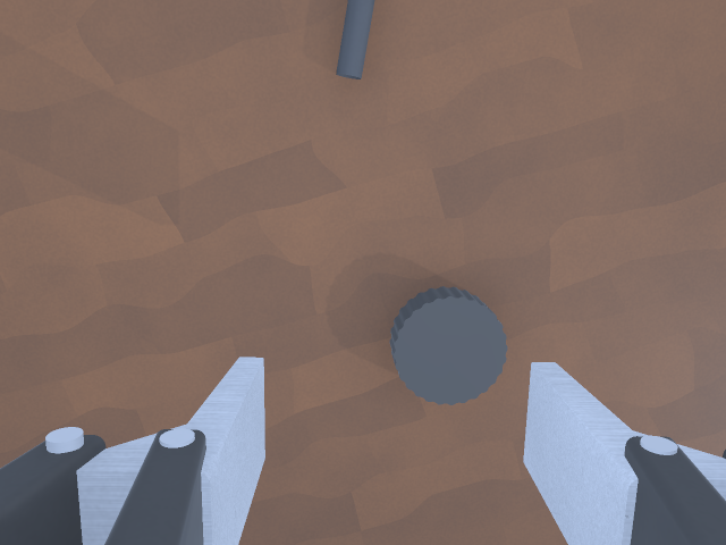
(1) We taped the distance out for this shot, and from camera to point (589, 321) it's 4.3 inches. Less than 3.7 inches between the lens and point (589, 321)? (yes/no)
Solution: no
